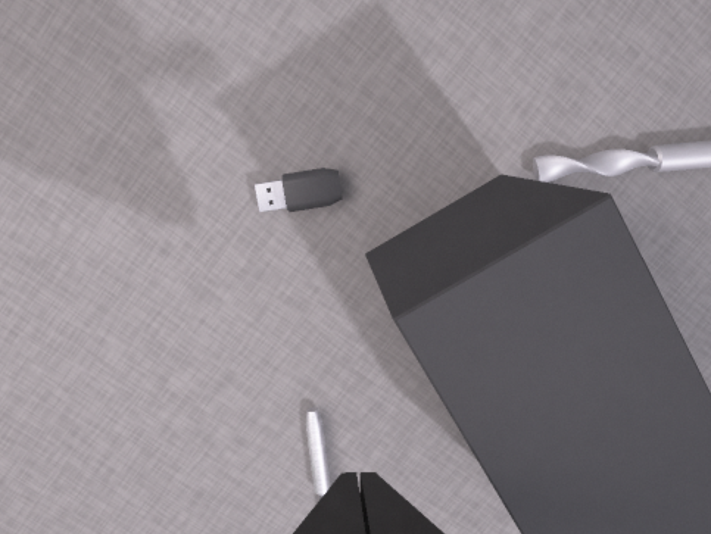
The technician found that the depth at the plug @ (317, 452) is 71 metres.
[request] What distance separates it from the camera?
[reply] I think there's been a mix-up: it looks like 0.262 metres, not 71 metres.
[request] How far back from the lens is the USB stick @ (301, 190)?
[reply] About 0.233 metres from the camera.
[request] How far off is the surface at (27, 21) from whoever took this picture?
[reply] It's about 0.22 metres away.
